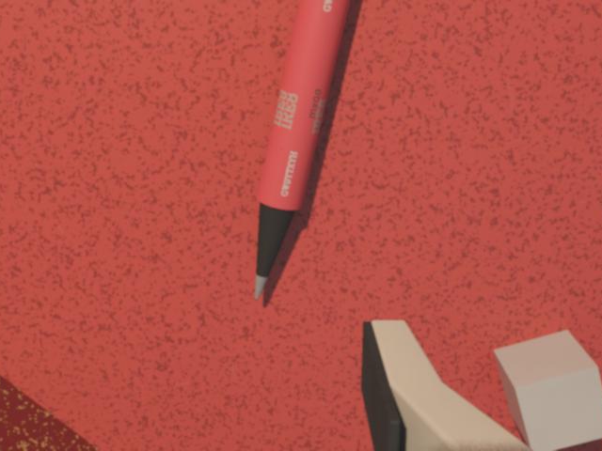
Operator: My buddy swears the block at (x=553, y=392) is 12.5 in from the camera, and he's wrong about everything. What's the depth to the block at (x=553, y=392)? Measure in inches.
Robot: I'd say 10.7 in.
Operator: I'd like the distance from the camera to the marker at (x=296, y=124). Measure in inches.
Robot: 10 in or so.
